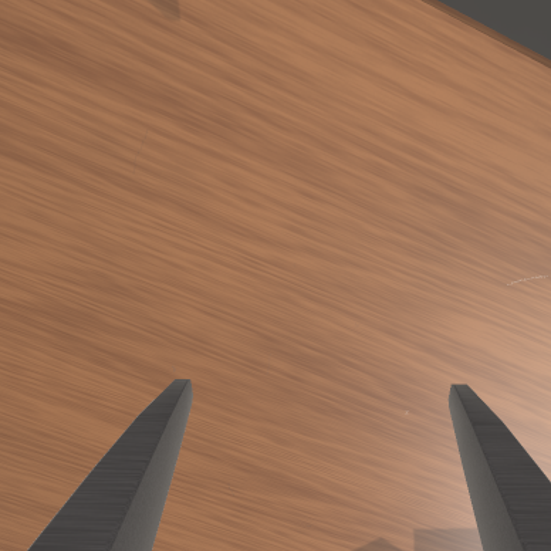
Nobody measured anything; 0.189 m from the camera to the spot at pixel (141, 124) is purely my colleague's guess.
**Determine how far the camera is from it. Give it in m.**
0.159

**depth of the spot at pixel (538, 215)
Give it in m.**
0.153

